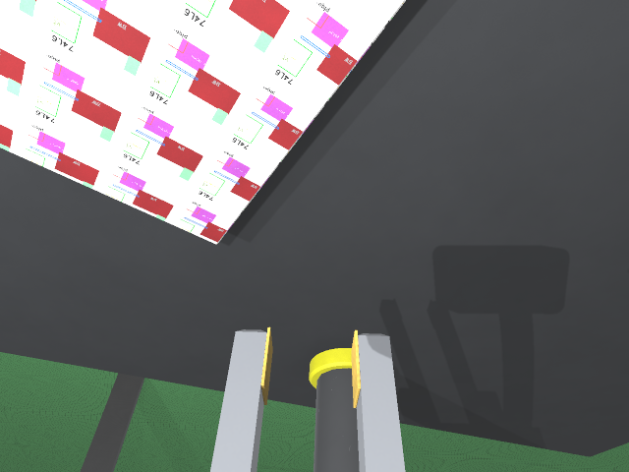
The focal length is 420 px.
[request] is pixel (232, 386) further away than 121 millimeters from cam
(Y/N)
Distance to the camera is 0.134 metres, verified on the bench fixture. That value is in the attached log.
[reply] Y
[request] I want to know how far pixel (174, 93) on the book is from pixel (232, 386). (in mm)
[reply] 266 millimeters
